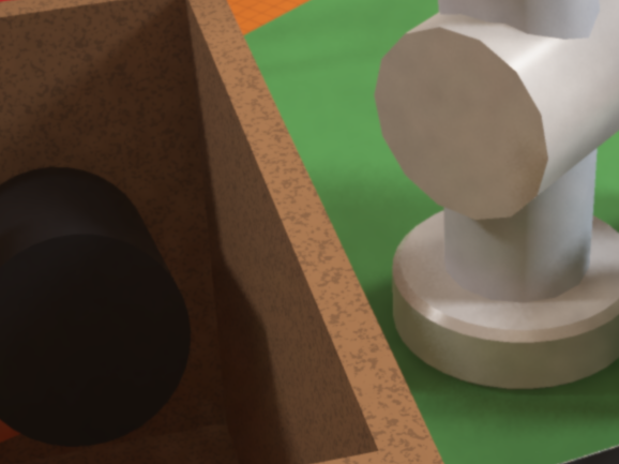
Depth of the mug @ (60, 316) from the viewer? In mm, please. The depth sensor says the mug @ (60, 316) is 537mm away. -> 537mm.
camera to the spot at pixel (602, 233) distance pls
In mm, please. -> About 787mm.
